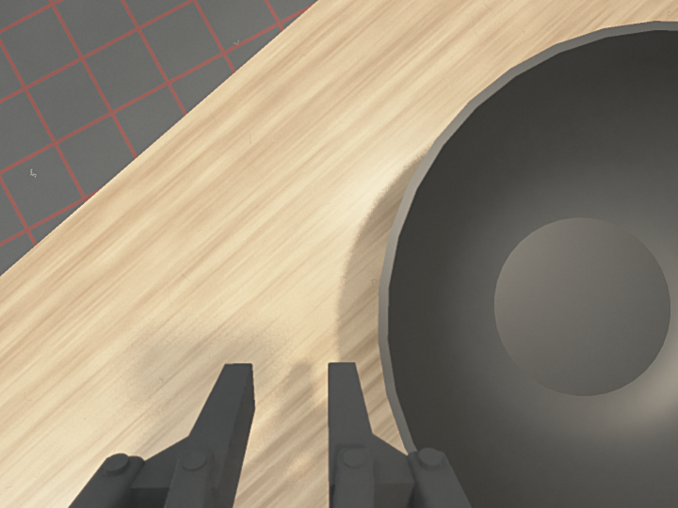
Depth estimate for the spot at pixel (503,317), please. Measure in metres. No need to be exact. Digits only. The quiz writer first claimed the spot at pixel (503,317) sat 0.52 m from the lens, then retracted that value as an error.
0.19

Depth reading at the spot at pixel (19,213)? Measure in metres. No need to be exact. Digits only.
0.19

